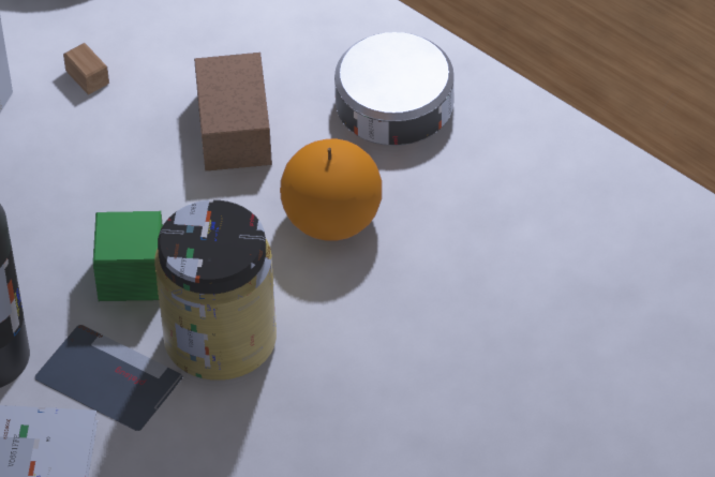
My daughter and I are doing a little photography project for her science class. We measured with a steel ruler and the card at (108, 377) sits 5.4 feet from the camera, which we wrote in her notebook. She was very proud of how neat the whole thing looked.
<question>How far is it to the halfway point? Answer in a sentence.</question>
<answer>That would be 2.7 feet.</answer>
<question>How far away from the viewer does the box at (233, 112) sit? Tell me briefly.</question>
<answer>5.7 feet from the camera.</answer>
